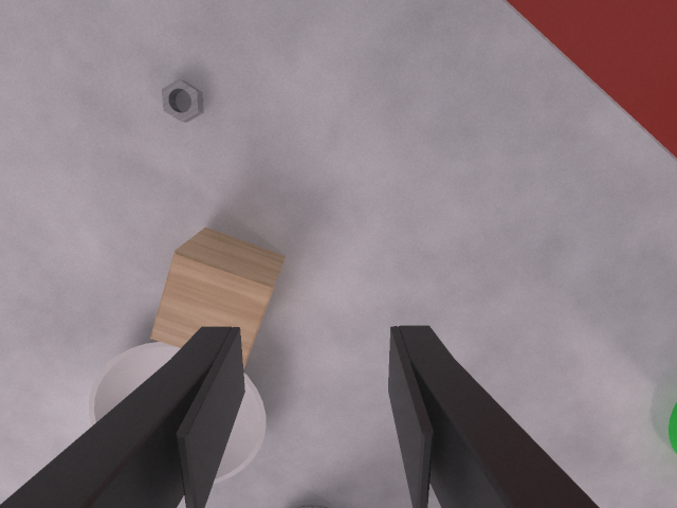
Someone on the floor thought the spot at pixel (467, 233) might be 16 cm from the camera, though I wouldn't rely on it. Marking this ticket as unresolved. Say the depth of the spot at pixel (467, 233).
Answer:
21.3 cm.
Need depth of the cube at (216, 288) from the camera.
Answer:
17.2 cm.
